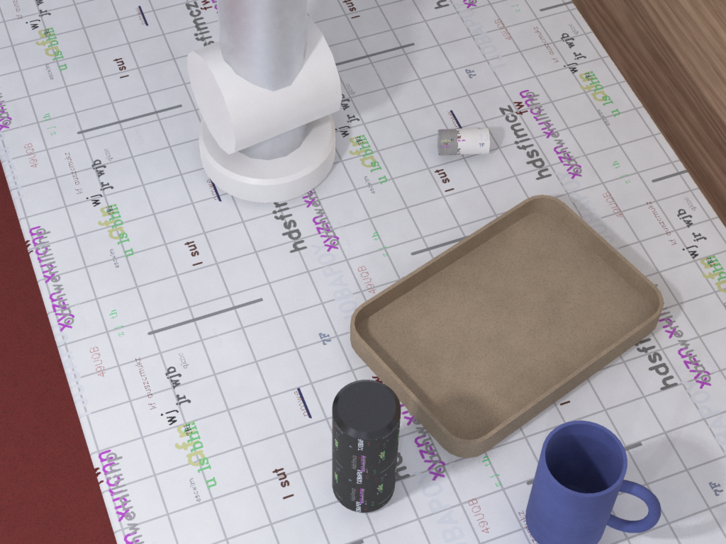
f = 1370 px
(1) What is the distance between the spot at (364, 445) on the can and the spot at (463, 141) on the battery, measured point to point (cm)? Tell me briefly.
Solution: Roughly 41.9 centimeters.
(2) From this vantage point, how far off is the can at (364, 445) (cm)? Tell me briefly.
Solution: The camera is 104.6 centimeters from the can at (364, 445).
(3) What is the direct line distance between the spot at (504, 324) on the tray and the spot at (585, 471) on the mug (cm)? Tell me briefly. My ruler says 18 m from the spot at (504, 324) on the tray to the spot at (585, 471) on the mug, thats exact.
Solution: 18 m can't be right. It looks like about 17.8 centimeters.
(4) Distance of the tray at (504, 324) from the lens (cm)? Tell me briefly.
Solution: I'd estimate 125.6 centimeters.
